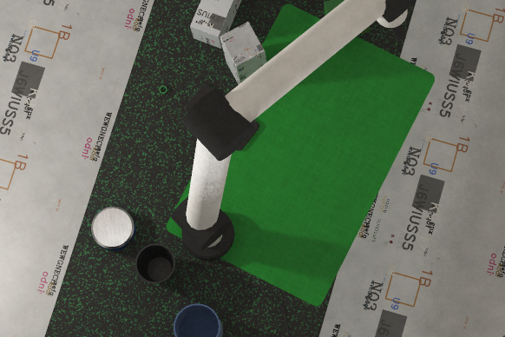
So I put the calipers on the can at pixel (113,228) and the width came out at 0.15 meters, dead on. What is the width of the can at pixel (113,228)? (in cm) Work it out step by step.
Physical span ~ 15.0 cm (your figure)
So the width is 15.0 cm.
